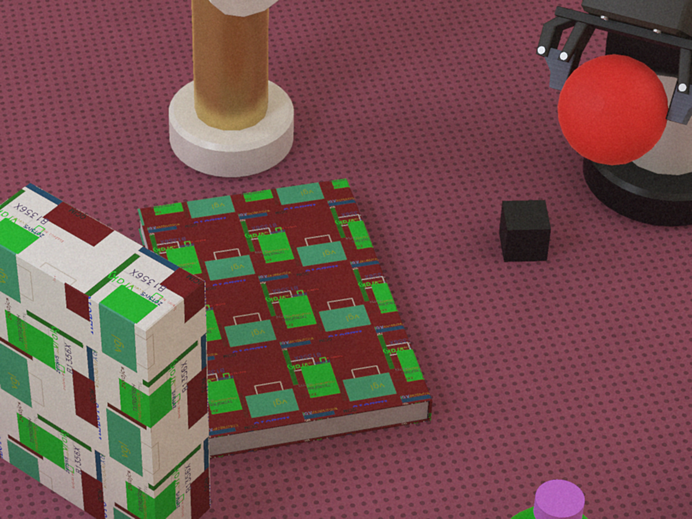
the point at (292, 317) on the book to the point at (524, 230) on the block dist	20 centimeters
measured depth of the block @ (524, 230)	164 centimeters
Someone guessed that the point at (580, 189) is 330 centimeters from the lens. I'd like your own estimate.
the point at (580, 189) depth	173 centimeters
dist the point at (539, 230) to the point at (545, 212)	2 centimeters
